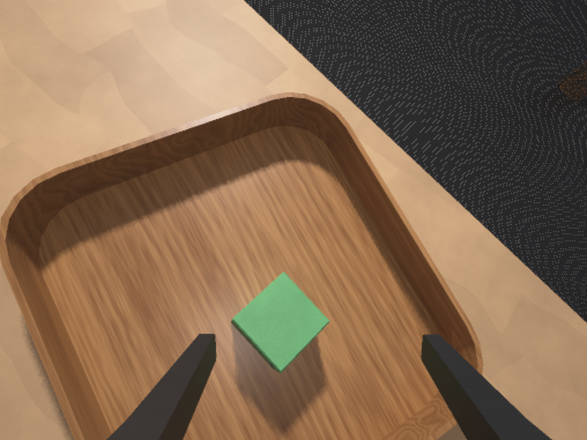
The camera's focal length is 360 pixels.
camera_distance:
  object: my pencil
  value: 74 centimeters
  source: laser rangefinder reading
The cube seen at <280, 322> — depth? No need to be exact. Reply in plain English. The cube seen at <280, 322> sits 22 centimeters from the camera.
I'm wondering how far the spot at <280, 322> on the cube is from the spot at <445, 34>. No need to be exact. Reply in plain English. Measured point to point, the spot at <280, 322> on the cube and the spot at <445, 34> are 195 centimeters apart.
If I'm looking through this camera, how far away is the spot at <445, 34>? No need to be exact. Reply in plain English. The distance between the lens and the spot at <445, 34> is 176 centimeters.
